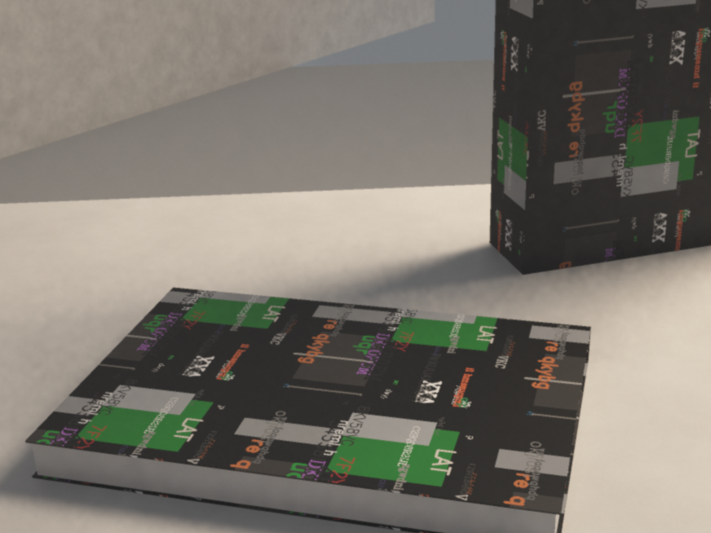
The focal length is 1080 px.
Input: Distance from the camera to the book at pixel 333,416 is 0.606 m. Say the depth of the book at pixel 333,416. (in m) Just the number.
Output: 0.606
